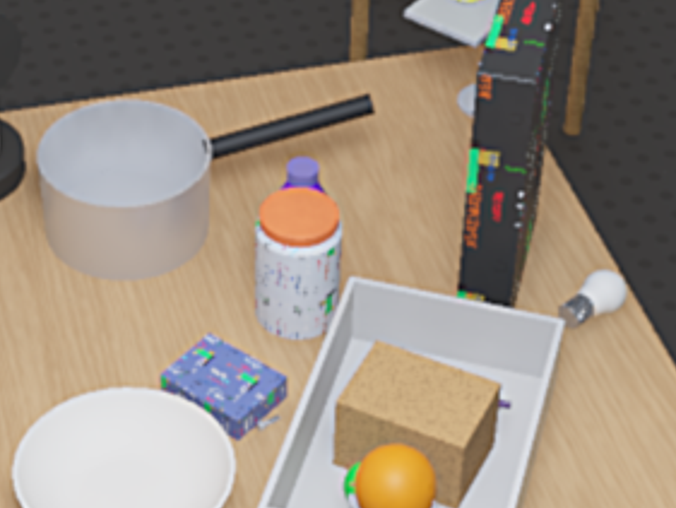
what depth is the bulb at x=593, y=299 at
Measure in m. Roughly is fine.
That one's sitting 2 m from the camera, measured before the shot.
2 m

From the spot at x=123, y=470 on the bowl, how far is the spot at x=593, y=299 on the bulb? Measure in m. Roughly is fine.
0.5 m

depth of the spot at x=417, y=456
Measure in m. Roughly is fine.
1.7 m

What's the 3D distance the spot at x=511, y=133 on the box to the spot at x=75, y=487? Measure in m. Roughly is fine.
0.5 m

